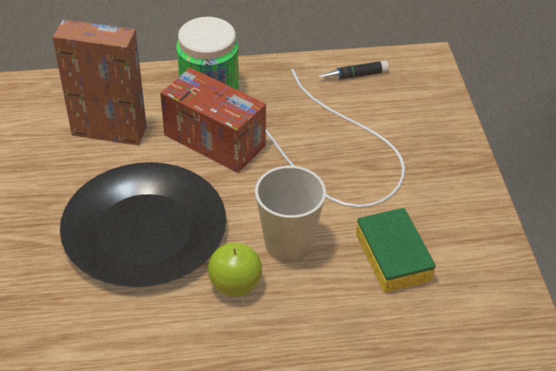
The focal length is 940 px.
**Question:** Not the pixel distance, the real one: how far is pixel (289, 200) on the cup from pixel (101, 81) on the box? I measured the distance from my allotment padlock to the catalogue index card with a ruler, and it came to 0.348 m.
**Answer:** 0.278 m

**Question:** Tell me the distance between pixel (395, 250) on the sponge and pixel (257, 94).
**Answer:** 0.344 m

